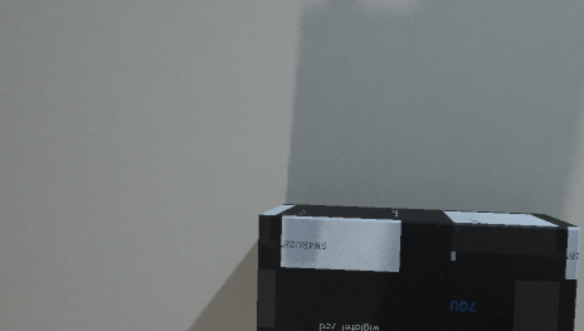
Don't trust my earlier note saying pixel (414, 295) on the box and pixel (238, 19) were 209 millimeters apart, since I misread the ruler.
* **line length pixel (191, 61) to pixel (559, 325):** 175 millimeters
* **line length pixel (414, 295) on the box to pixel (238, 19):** 133 millimeters
